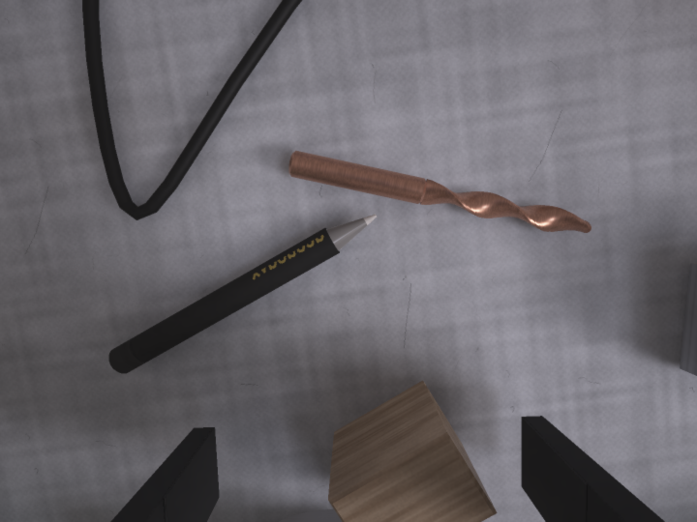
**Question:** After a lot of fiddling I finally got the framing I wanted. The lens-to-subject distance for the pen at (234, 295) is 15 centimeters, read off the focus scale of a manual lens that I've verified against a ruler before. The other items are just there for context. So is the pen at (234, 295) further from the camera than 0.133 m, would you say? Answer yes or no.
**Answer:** yes

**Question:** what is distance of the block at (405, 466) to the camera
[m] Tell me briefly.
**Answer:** The range from the camera to the block at (405, 466) is 0.122 m.

